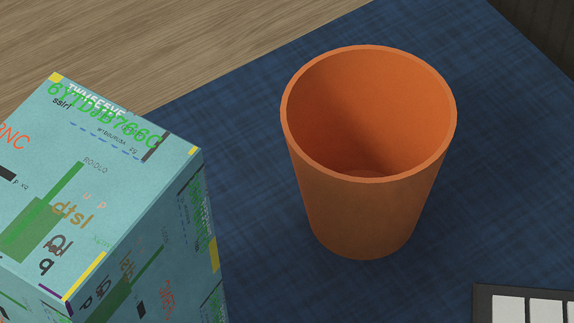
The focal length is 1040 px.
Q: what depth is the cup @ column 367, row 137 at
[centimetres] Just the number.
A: 57.9
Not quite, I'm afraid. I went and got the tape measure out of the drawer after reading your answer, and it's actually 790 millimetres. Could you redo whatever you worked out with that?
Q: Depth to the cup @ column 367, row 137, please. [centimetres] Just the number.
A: 79
